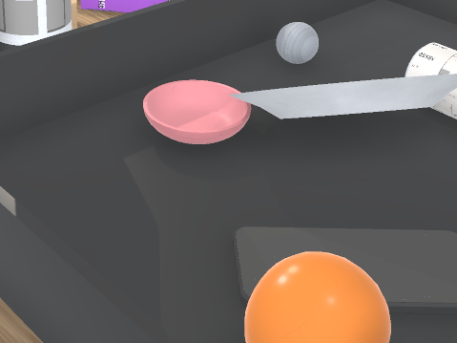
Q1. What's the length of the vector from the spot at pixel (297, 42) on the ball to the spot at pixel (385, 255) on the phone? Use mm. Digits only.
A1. 281

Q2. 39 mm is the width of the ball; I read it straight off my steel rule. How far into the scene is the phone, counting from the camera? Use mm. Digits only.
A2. 544

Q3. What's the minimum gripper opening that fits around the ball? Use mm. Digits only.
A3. 39

